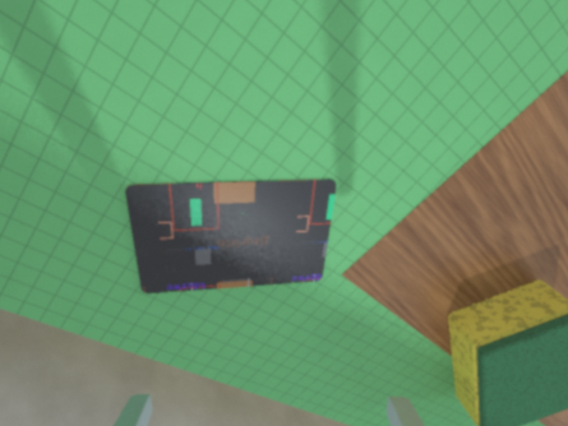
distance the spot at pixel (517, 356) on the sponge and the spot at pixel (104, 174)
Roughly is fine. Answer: ~21 cm
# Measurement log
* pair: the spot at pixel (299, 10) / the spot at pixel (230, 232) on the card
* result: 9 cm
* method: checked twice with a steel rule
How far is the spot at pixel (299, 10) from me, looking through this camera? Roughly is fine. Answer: ~13 cm
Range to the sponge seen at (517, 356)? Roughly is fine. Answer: ~20 cm
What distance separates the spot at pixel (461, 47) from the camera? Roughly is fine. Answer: ~15 cm
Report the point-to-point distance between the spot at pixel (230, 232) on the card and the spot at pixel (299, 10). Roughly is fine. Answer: 9 cm
